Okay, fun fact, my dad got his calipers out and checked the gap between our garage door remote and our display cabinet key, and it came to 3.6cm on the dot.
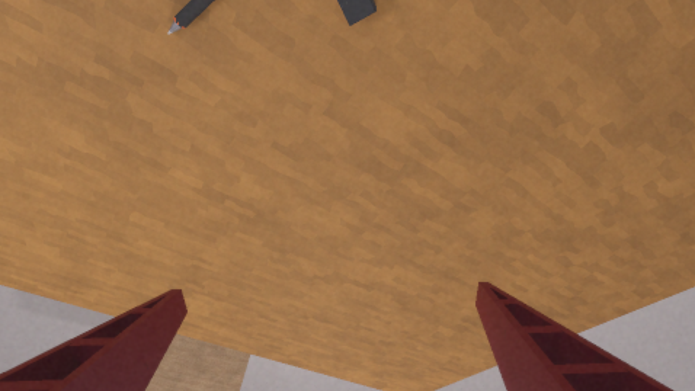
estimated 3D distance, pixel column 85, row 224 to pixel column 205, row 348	183cm
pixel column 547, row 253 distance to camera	41.6cm
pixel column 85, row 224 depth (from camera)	44.8cm
